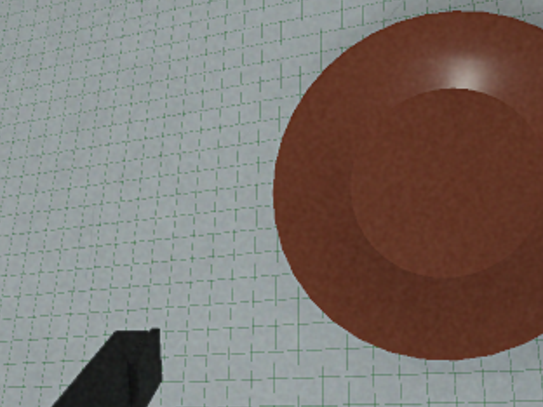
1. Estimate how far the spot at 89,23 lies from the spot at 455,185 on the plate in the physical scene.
28.2 centimetres or so.
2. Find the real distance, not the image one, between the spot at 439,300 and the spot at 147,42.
25.5 centimetres
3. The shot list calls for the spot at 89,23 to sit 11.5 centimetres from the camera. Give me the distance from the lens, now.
44.9 centimetres, roughly.
